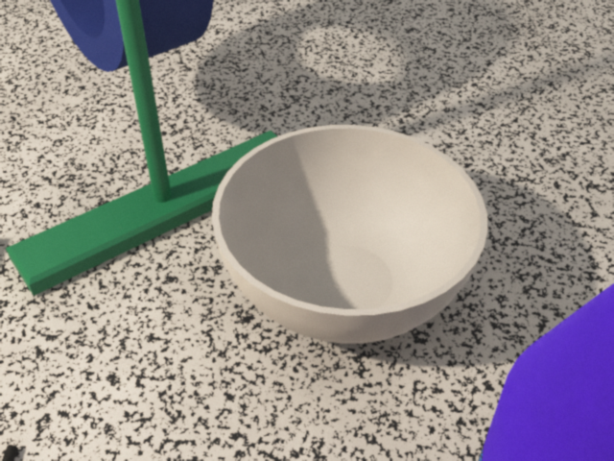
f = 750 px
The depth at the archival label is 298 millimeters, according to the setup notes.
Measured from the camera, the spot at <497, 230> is 395 millimeters away.
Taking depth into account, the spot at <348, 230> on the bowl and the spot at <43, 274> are 151 millimeters apart.
